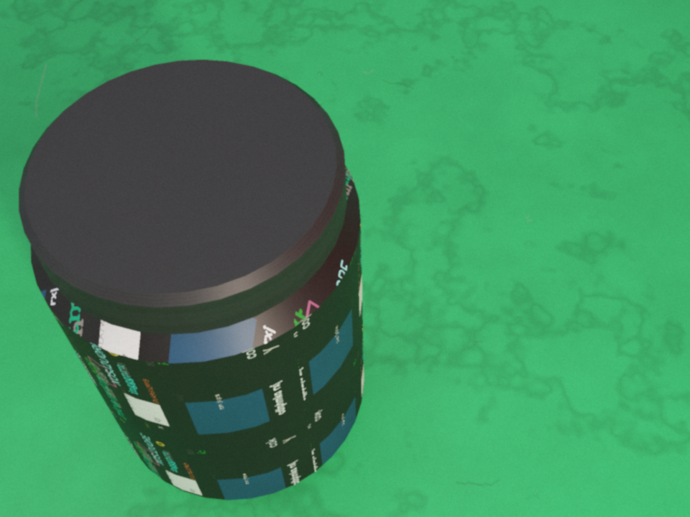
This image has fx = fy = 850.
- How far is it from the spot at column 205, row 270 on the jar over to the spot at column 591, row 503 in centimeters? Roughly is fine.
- ~15 centimetres
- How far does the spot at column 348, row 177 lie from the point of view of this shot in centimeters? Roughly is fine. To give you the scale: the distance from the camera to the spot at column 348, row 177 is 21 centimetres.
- 21 centimetres
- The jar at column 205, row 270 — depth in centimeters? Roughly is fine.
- ~17 centimetres
